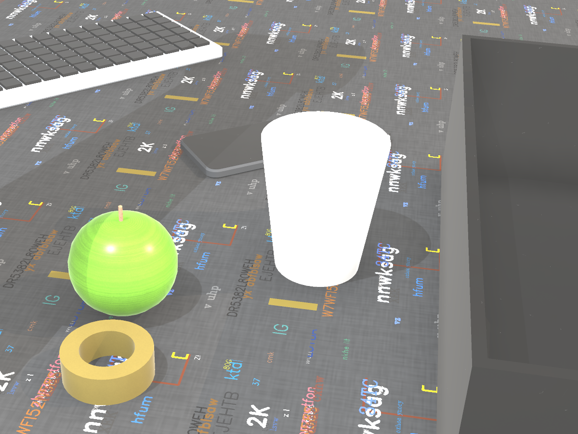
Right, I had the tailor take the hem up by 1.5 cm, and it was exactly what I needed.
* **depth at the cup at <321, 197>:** 57 cm
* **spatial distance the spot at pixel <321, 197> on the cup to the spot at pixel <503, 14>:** 66 cm
